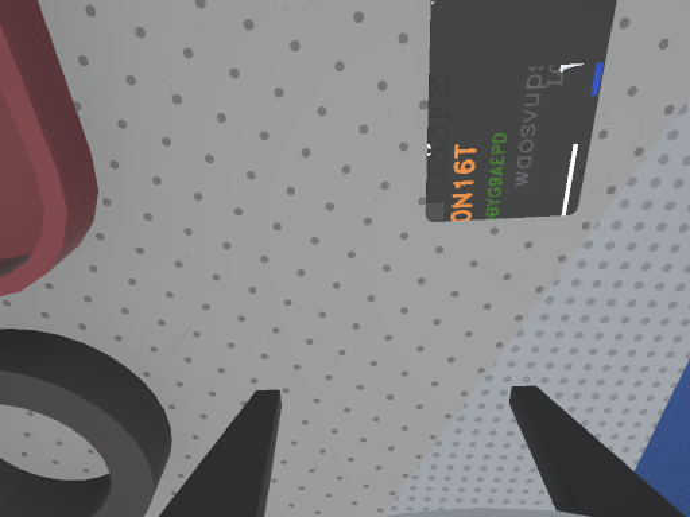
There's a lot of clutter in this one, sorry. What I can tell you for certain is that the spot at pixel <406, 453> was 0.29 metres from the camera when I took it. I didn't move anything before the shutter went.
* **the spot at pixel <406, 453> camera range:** 0.29 metres.
